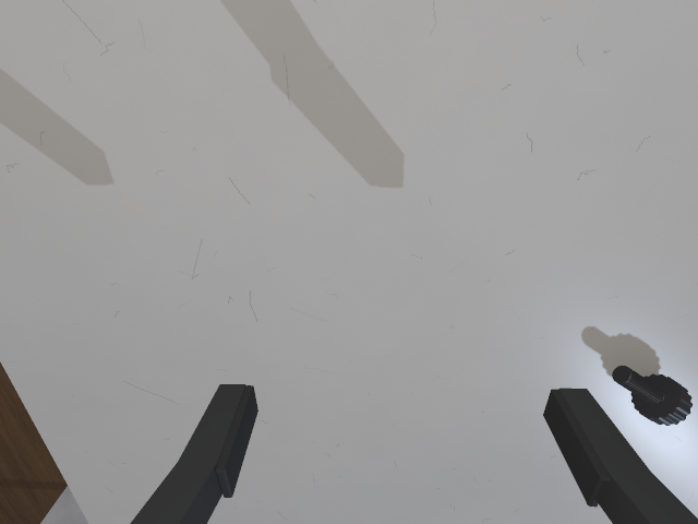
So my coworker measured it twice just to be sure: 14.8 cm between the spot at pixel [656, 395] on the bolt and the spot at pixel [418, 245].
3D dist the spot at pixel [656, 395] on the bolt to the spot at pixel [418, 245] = 14.8 cm
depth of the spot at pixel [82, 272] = 20.1 cm
